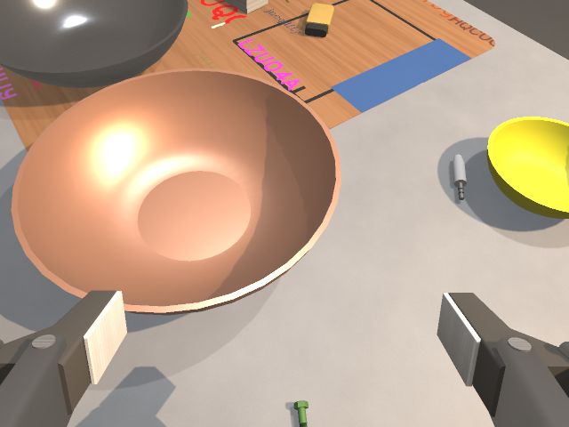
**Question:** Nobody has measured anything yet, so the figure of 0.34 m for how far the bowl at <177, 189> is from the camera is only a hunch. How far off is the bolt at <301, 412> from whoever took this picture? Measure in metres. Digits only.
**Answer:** 0.21

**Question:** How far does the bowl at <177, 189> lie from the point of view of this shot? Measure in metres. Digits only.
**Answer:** 0.29

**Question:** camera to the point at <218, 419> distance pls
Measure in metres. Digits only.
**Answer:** 0.21

